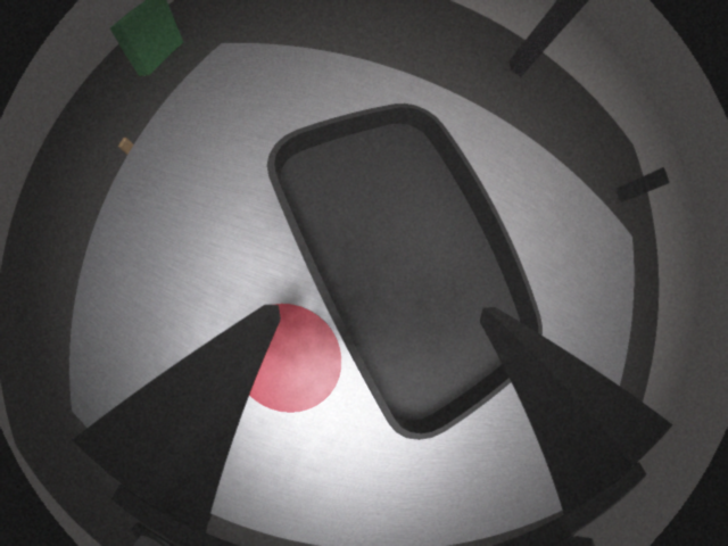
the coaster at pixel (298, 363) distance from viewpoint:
16.7 cm
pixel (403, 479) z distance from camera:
16.8 cm
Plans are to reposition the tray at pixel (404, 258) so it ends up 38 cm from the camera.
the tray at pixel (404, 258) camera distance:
19 cm
